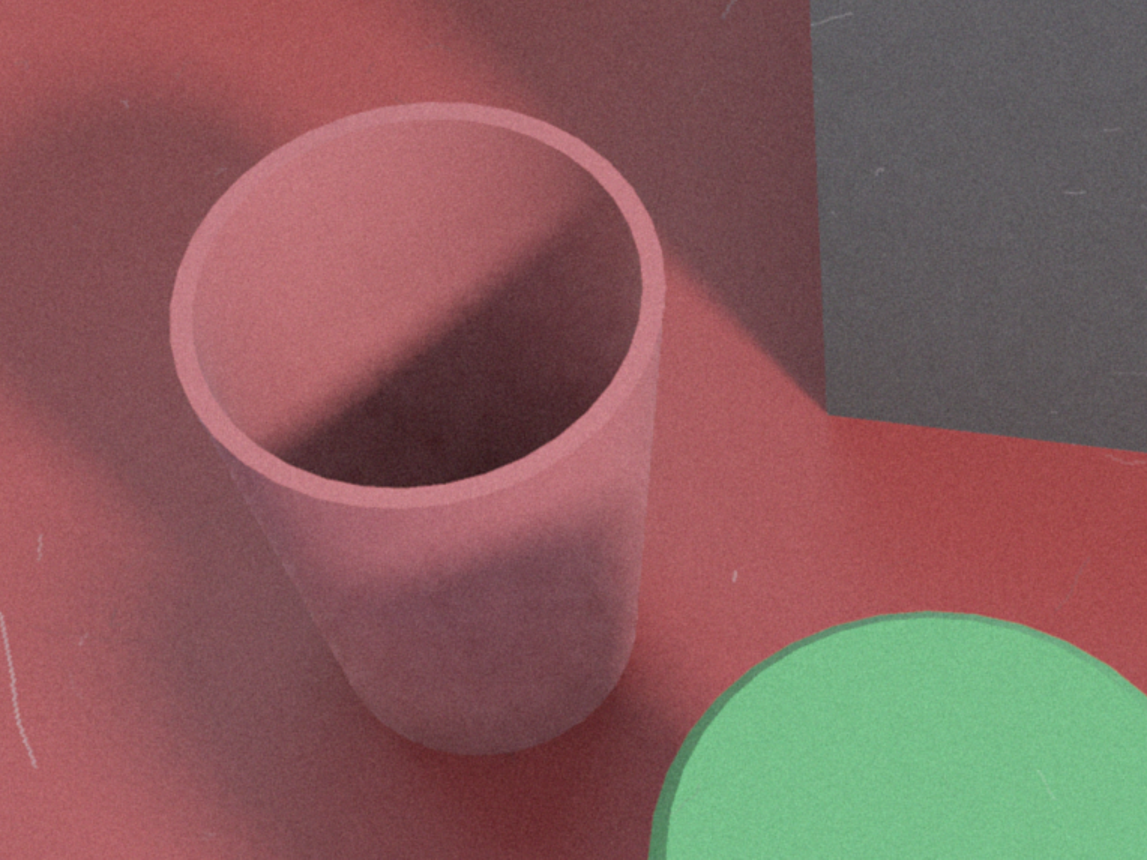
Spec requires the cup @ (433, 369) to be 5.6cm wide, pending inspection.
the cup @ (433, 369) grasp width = 6.2cm.
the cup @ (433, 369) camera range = 47.7cm.
